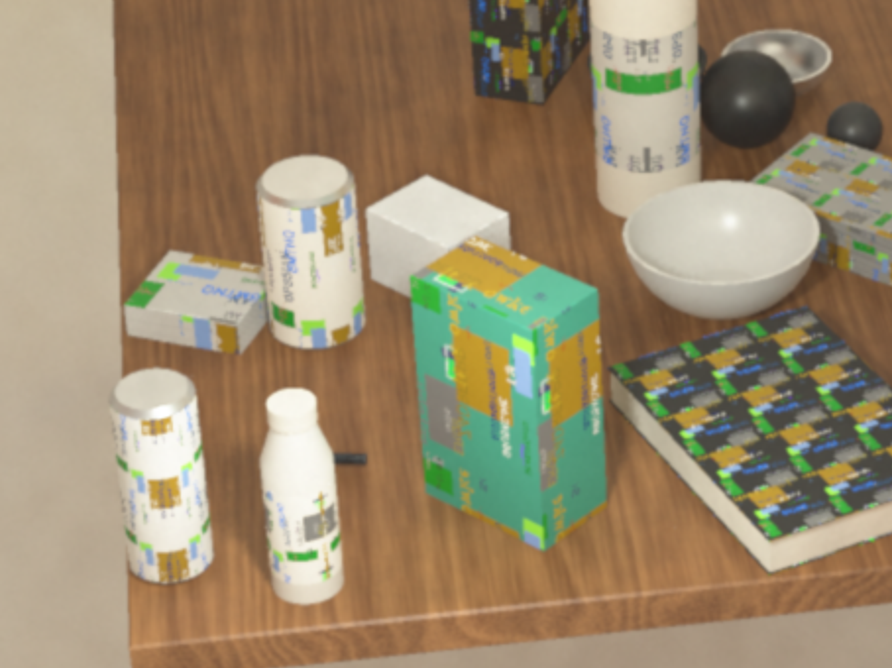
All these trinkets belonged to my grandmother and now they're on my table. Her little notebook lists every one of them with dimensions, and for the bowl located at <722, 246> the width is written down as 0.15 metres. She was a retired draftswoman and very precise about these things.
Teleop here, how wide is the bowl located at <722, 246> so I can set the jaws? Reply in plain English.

0.15 metres

